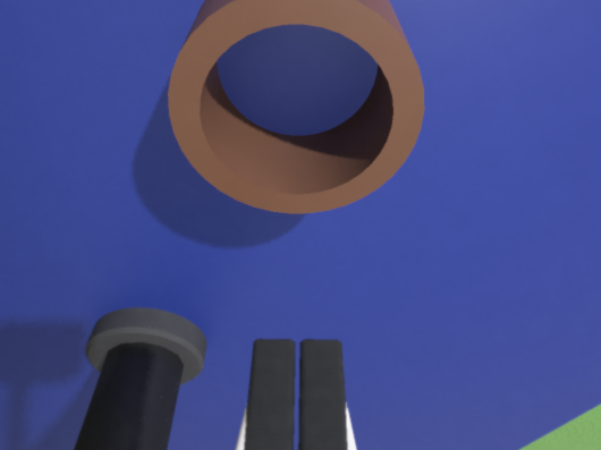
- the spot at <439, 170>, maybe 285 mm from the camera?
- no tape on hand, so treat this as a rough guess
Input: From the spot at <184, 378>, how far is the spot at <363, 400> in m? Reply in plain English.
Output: That's roughly 0.179 m.
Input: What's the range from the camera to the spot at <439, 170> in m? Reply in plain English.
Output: 0.256 m.
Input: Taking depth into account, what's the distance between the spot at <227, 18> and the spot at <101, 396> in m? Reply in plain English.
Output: Around 0.272 m, point to point.
